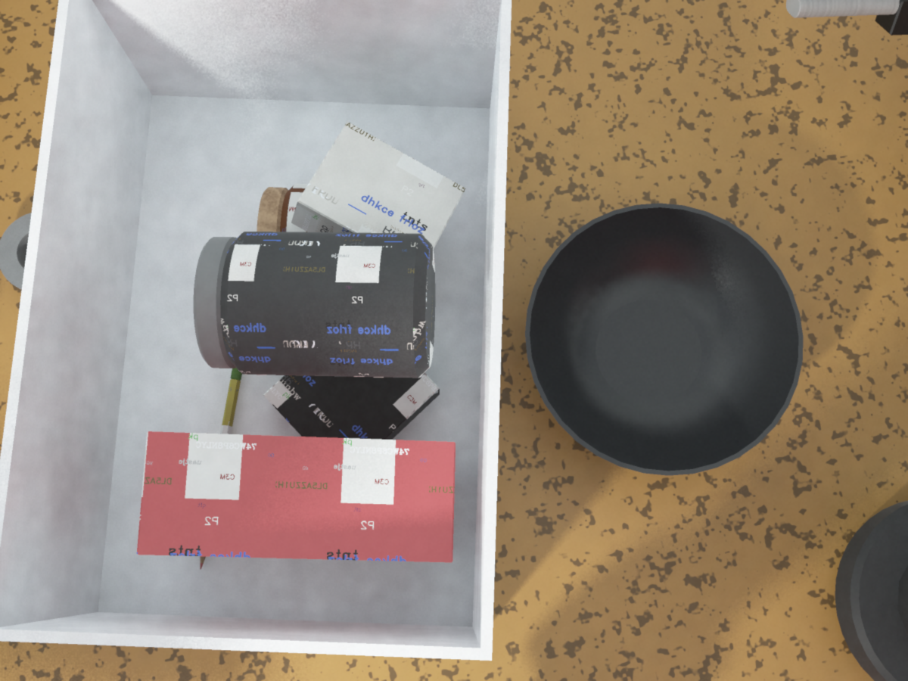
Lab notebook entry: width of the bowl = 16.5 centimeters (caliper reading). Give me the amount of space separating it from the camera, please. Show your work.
Actual span = 16.5 cm (from the question)
Opposite edges: (565, 240), (763, 437)
Span in pixels = sqrt((763 - 565)**2 + (437 - 240)**2) = 279 px
Focal length ~ 1040 px
Depth = focal length * actual span / span in pixels = 1040 * 16.5 / 279 = 61.5 cm
